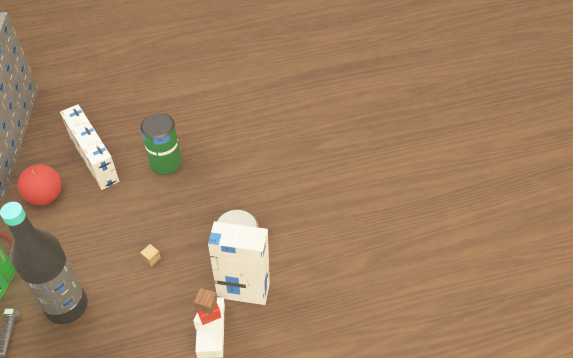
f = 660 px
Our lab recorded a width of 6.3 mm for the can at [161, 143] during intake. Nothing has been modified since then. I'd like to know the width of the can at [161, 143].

6.3 mm can't be right. It looks like about 6.3 cm.

